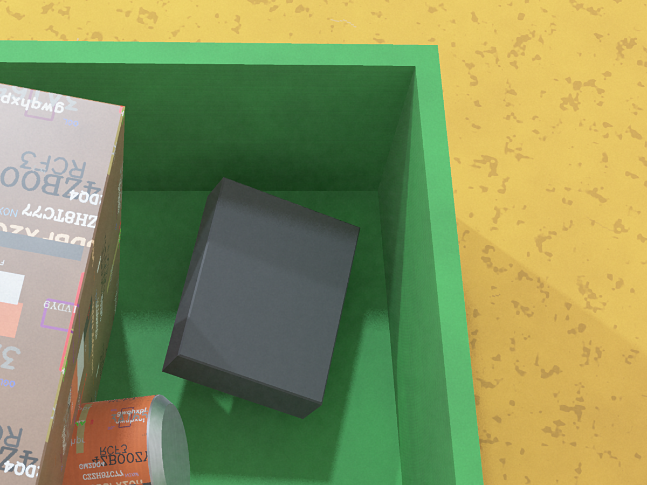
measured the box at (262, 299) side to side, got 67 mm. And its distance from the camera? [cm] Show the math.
True size: about 6.7 cm (as stated)
Edges: (186, 277), (340, 318)
Size in the image = sqrt((340 - 186)^2 + (318 - 277)^2) = 159 px
Focal length: about 1820 px
Distance from the camera = focal length * true size / size in the image = 1820 * 6.7 / 159 = 76.7 cm
